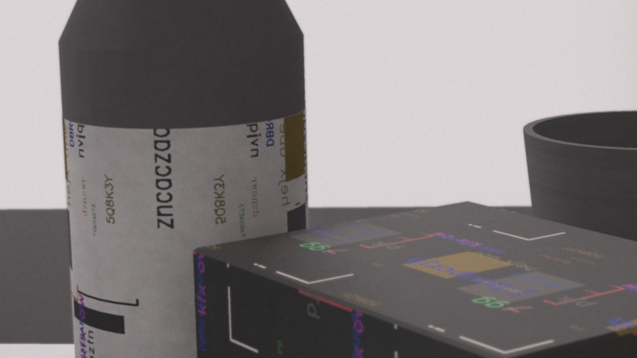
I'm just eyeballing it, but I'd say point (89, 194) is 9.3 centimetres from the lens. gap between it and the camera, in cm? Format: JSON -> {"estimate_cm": 39.9}
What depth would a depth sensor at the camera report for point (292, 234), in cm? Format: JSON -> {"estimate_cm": 38.1}
